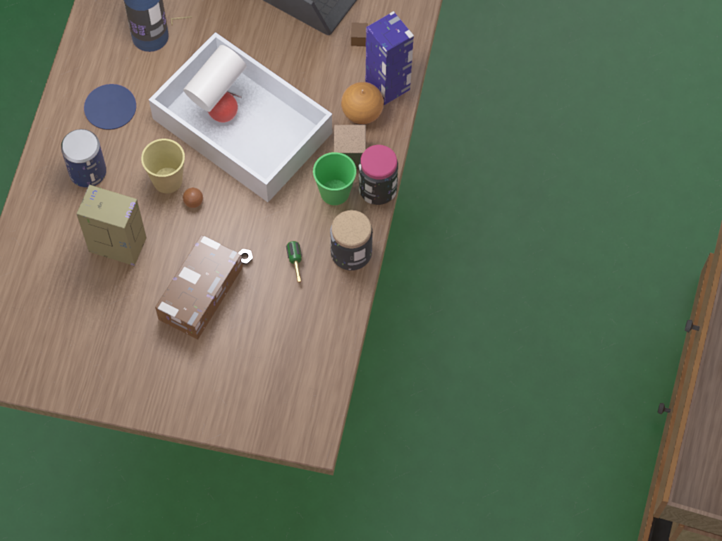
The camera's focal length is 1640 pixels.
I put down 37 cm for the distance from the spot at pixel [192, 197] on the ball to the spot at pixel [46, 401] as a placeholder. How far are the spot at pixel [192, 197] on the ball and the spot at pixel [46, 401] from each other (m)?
0.48
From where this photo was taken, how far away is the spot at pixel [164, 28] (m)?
3.31
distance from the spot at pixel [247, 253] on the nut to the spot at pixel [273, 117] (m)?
0.31
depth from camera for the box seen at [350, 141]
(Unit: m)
3.18
